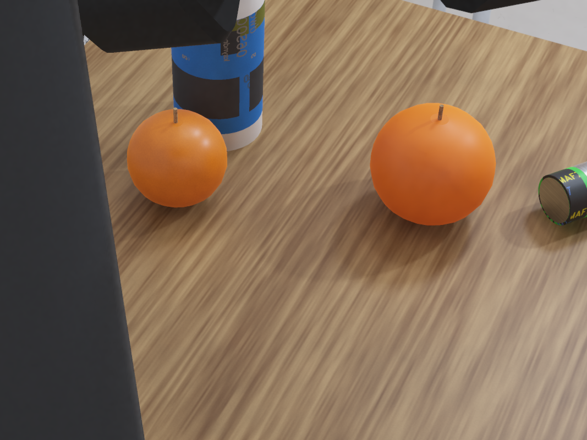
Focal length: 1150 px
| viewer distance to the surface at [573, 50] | 34.2 inches |
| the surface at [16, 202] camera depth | 9.9 inches |
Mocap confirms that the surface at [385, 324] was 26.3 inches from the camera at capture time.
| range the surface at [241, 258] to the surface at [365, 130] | 6 inches |
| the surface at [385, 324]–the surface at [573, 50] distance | 12.9 inches |
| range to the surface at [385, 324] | 26.3 inches |
